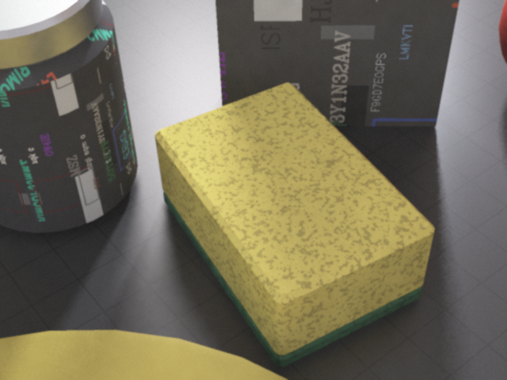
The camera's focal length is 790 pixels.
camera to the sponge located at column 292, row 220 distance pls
~26.7 centimetres.

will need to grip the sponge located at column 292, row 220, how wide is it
~7.1 centimetres.

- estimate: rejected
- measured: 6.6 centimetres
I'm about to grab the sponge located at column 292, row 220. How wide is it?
6.6 centimetres.

